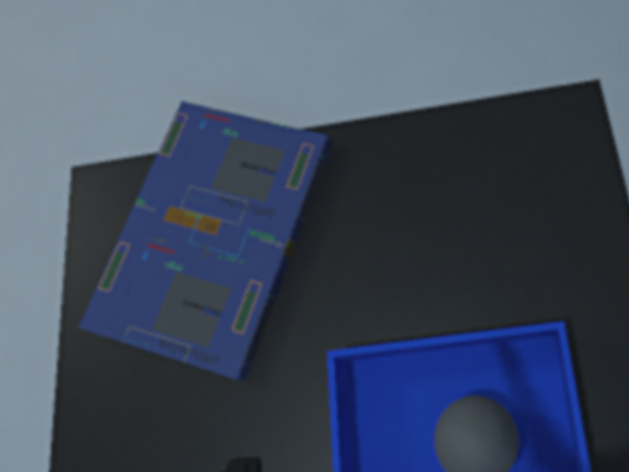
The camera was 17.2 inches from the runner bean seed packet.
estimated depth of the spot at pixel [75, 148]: 24.4 inches
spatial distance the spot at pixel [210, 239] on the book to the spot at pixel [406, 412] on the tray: 8 inches
